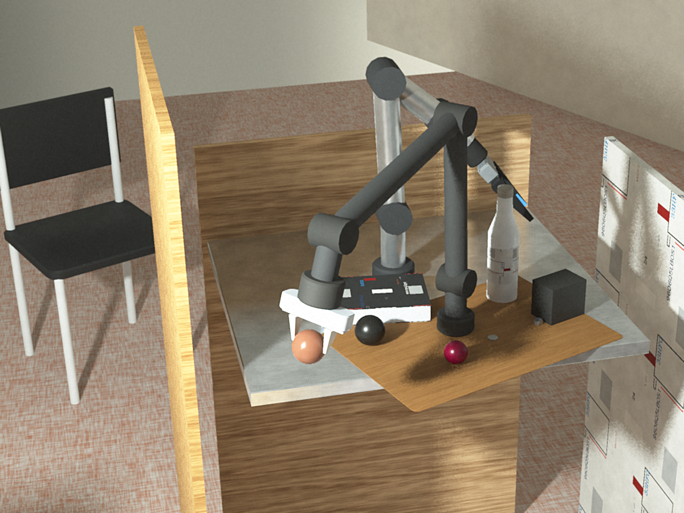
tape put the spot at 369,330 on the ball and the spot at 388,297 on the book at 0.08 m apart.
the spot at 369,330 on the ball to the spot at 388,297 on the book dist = 0.08 m
